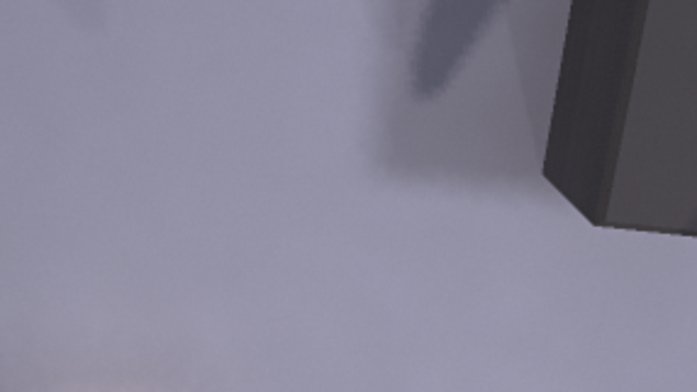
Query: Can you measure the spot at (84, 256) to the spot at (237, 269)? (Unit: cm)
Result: 3.7 centimetres
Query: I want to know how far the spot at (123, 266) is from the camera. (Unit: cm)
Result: 19.2 centimetres
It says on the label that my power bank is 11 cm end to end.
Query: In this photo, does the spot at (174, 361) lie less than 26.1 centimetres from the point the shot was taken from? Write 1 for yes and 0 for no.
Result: 1
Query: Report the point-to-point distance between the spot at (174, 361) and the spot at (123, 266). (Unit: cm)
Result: 2.7 centimetres
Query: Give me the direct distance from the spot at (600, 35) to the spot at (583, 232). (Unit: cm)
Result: 5.5 centimetres
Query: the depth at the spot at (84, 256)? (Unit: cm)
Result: 19.2 centimetres
